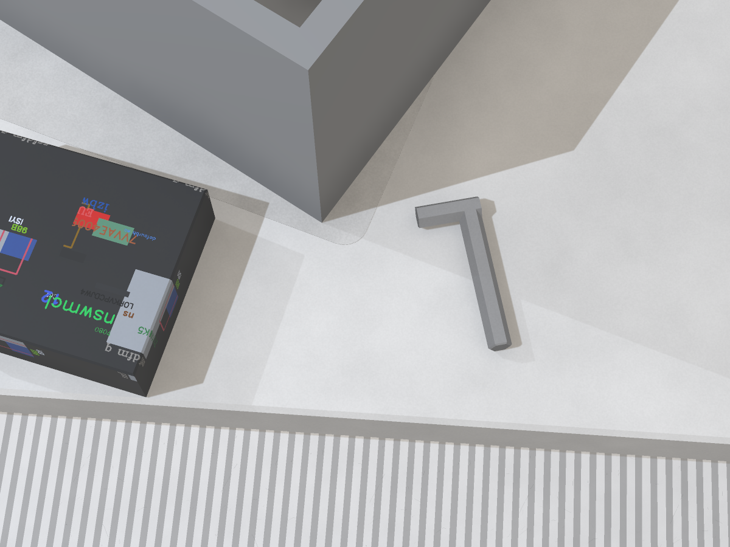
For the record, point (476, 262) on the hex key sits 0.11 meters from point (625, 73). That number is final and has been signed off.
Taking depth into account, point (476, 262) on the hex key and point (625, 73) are 0.11 meters apart.
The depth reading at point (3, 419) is 1.5 meters.
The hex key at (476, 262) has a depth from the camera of 0.526 meters.
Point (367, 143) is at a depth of 0.535 meters.
